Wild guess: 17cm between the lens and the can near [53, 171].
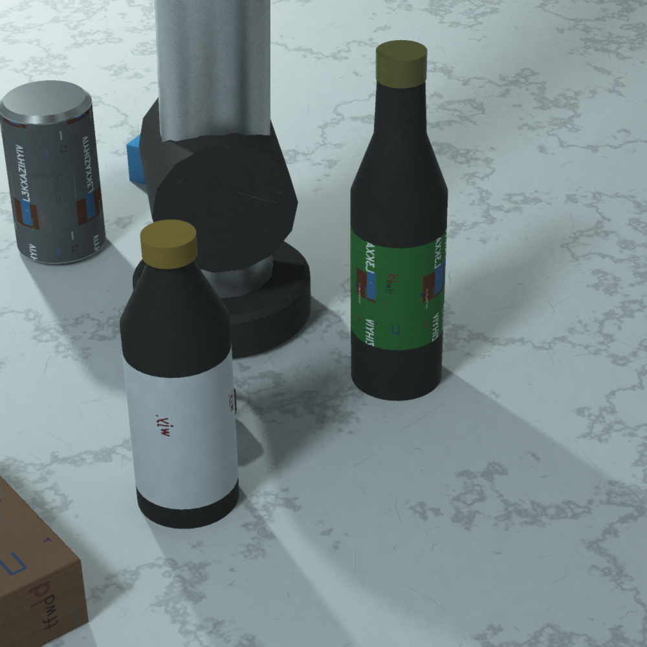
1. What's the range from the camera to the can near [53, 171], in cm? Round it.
approximately 112cm
